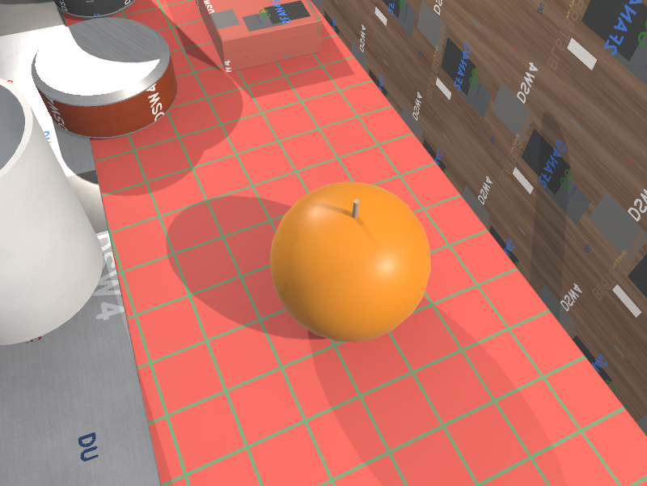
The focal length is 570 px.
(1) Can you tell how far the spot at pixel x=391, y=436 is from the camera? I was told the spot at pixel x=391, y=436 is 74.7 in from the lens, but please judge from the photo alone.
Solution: approximately 10.5 in
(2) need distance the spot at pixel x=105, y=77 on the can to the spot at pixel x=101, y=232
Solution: approximately 3.8 in
